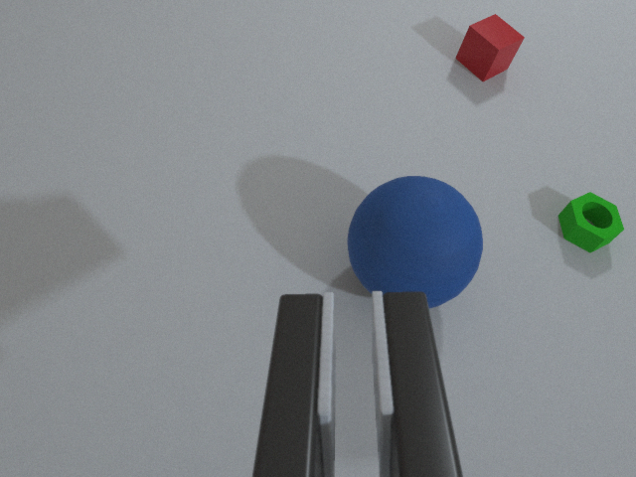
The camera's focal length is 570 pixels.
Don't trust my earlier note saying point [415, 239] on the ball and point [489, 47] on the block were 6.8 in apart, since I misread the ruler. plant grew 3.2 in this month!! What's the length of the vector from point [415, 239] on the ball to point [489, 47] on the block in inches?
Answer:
7 in
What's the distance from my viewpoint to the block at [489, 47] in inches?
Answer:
13 in
